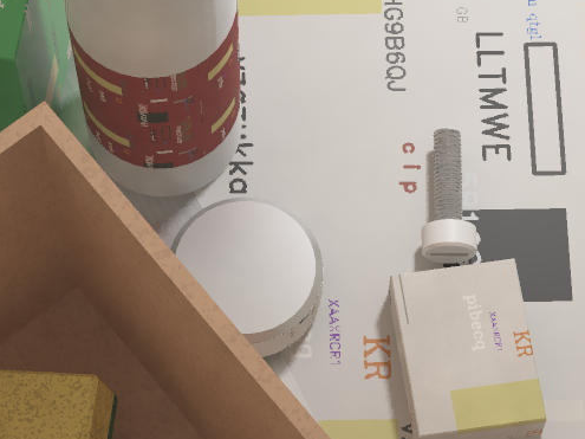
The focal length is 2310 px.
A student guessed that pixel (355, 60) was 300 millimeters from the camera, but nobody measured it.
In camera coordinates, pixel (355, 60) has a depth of 1339 millimeters.
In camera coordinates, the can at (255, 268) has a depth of 1251 millimeters.
